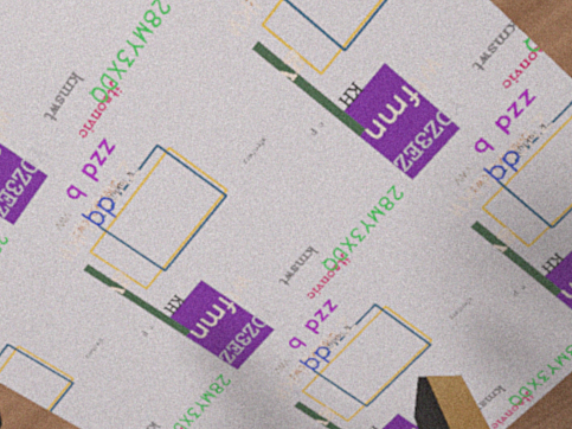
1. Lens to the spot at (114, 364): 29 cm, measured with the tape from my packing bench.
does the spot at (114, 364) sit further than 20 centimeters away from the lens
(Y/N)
Y
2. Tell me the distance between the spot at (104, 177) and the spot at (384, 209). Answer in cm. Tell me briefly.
Straight line: 12.7 centimeters.
